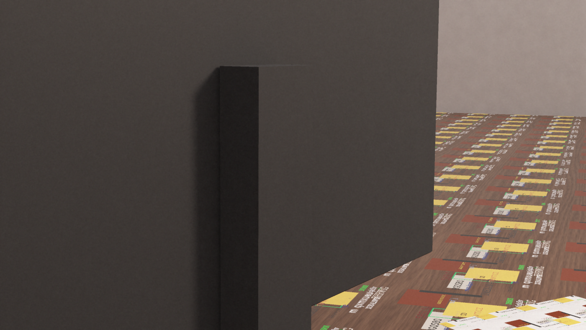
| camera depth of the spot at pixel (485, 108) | 388 centimetres. |
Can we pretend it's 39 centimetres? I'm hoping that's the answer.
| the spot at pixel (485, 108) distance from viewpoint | 388 centimetres. |
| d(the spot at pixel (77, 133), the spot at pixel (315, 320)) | 62 centimetres. |
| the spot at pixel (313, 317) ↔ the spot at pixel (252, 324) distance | 50 centimetres. |
